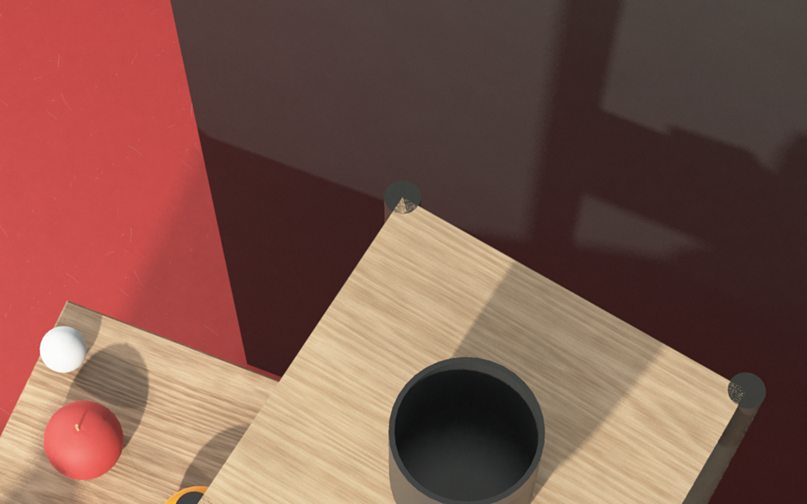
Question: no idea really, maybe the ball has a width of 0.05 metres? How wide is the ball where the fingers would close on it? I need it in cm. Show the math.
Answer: Depth ≈ 175.6 cm
Opposite edges: (40, 349), (86, 349)
Apparent span = 86 - 40 = 46 px
Focal length ≈ 2050 px
True span = depth × apparent span / focal length = 175.6 × 46 / 2050 = 3.9 cm
